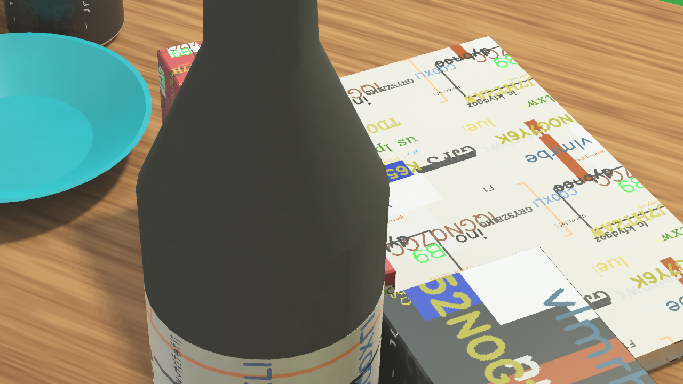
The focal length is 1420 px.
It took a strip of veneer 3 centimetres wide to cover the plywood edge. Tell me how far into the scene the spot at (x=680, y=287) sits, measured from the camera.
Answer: 64.8 centimetres.
